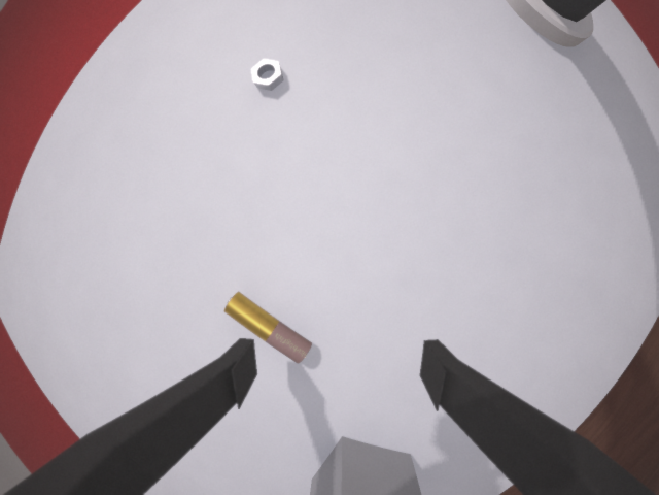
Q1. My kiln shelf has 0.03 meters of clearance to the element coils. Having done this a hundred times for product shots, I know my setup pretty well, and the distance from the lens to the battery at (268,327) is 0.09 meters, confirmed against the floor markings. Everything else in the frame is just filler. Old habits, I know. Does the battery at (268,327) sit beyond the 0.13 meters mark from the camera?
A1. nope

